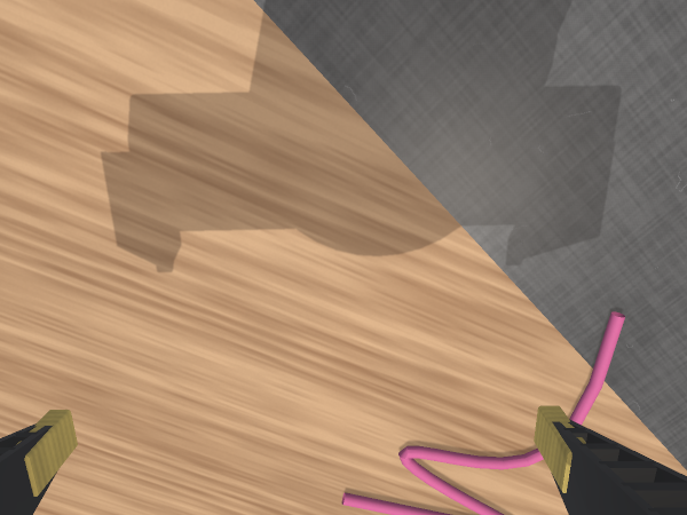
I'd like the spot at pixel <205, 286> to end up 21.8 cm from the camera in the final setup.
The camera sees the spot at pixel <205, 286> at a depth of 16.6 cm.
